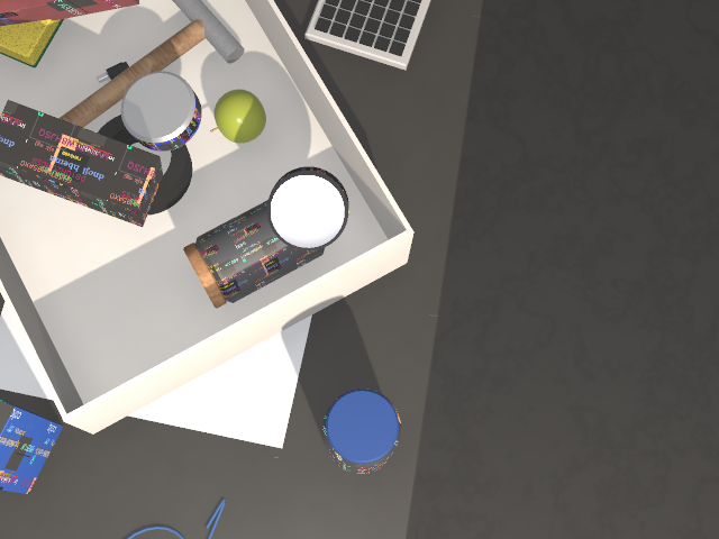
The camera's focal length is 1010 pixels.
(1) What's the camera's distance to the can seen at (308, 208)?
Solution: 104.4 centimetres.
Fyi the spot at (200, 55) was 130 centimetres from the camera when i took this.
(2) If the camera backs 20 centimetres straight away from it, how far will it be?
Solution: 150 centimetres.
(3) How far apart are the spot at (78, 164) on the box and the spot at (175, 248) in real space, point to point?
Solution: 18.5 centimetres.
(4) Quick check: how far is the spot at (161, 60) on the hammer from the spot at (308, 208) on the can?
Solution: 32.2 centimetres.
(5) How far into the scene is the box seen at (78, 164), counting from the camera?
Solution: 109 centimetres.
